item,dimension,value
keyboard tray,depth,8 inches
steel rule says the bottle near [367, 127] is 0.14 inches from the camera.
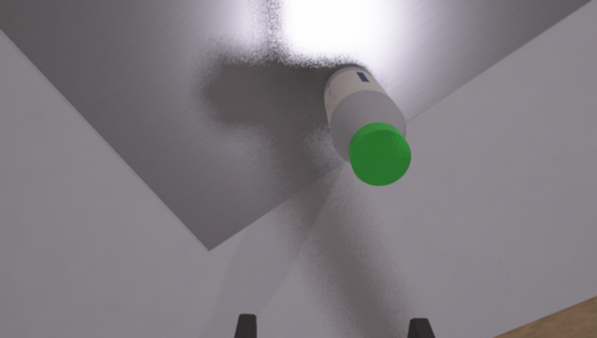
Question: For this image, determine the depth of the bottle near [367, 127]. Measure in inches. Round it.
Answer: That 0.14 inches doesn't fit this picture. I'd estimate 9 inches.

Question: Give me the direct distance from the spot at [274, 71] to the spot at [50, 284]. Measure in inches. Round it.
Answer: 12 inches

